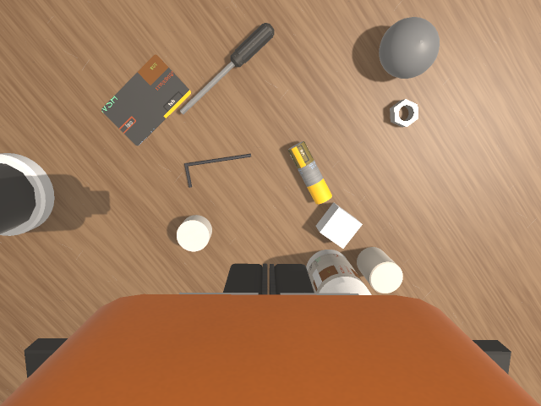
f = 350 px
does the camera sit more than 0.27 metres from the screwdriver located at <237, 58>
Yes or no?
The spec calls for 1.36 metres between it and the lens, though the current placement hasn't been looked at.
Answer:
yes
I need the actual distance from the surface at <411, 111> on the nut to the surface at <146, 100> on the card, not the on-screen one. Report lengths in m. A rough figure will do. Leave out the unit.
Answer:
0.29
